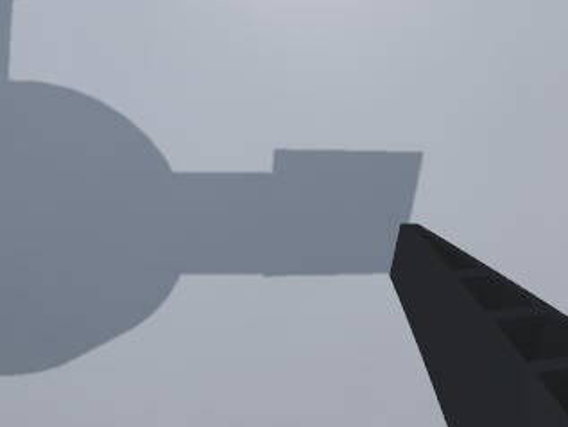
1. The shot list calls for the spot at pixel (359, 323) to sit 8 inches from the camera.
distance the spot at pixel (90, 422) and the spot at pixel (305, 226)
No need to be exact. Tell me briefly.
Straight line: 4 inches.
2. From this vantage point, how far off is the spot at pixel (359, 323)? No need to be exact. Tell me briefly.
Somewhere near 7 inches.
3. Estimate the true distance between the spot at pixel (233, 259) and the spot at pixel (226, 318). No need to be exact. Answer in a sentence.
My estimate is 1 inch.
